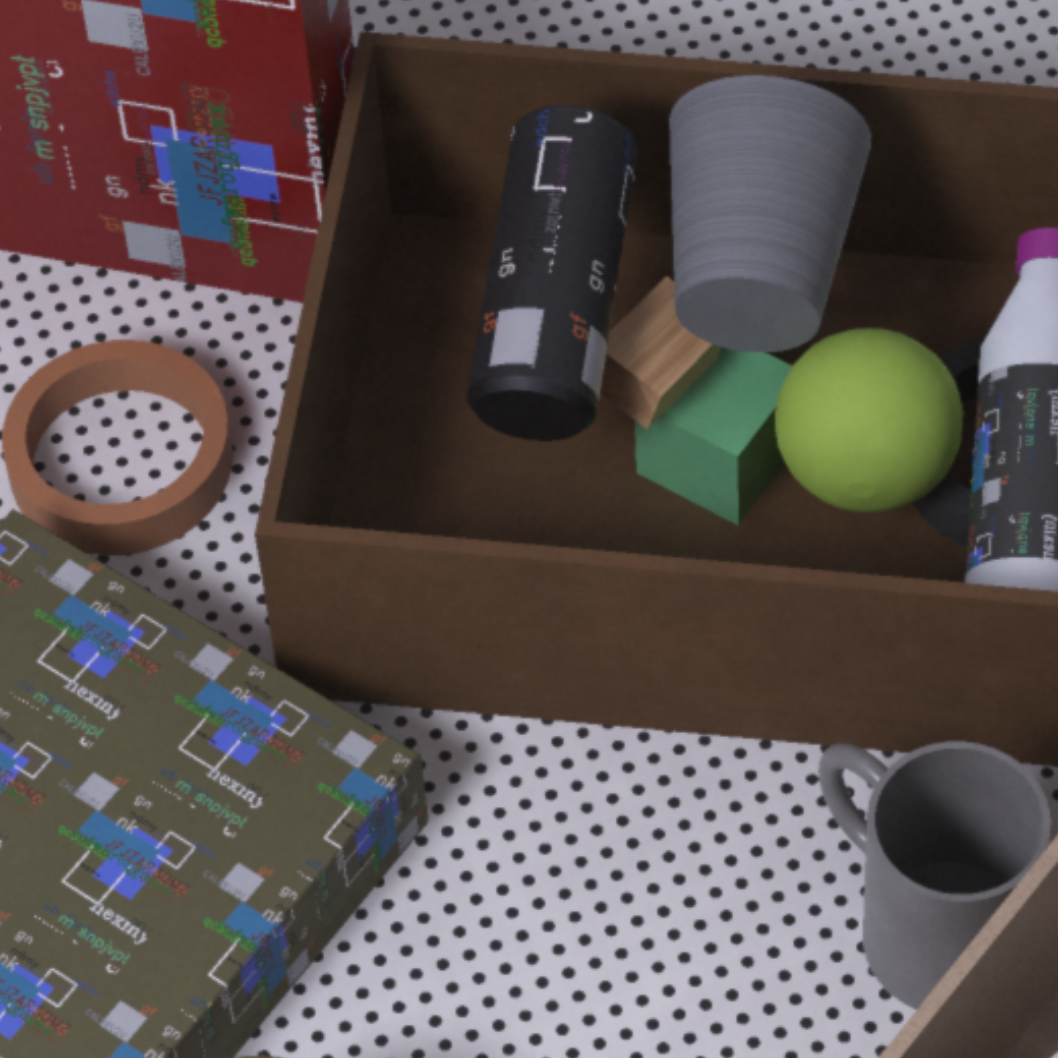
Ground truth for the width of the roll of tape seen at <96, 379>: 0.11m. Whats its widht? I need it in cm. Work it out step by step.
Real span ≈ 11.0 cm (given)
There's nothing to calculate: the width is 11.0 cm.
